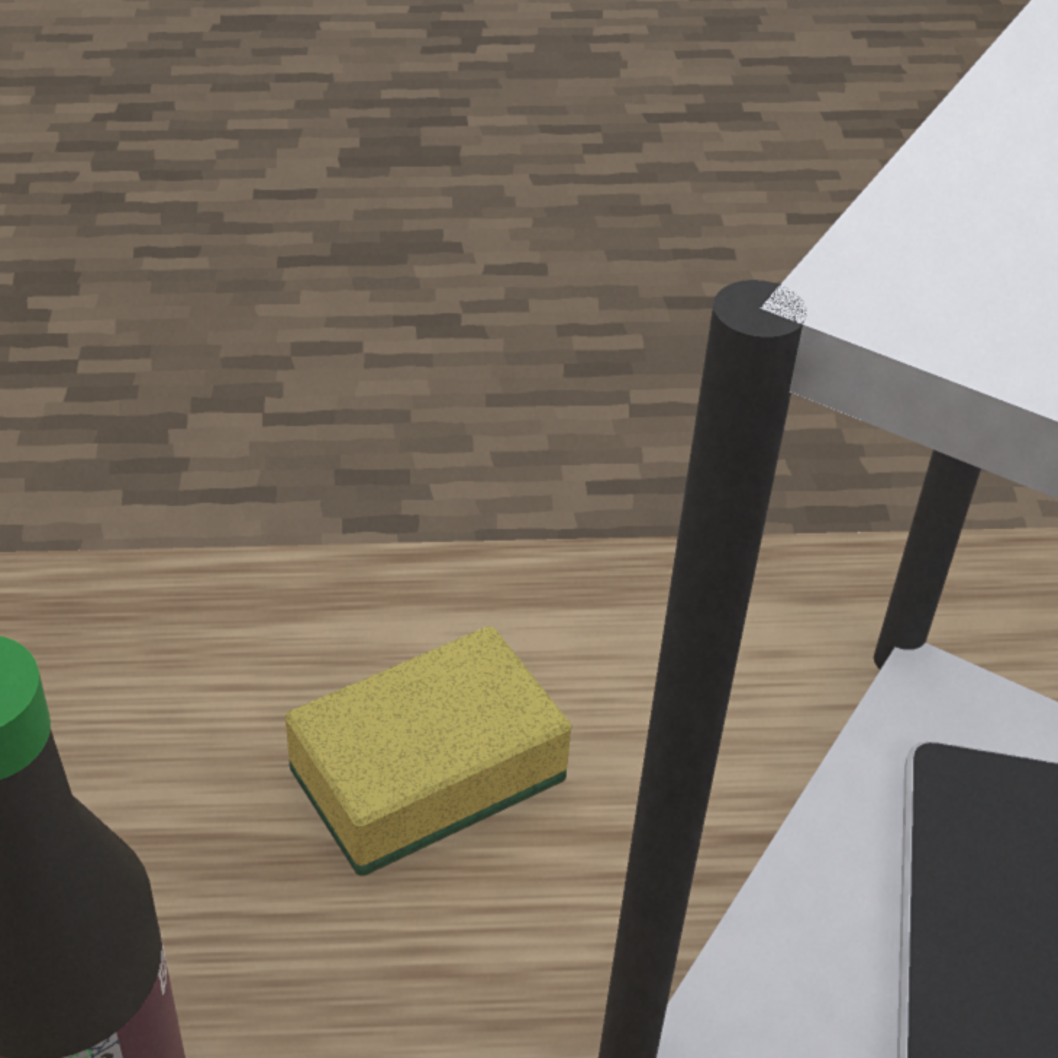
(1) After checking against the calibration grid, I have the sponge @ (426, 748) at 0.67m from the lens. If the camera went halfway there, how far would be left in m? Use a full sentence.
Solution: That would be 0.335 m.
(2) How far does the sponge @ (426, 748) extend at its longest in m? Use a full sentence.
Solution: The overall length of the sponge @ (426, 748) works out to 0.105 m.
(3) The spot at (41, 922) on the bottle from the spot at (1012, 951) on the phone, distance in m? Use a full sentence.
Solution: Taking depth into account, the spot at (41, 922) on the bottle and the spot at (1012, 951) on the phone are 0.362 m apart.
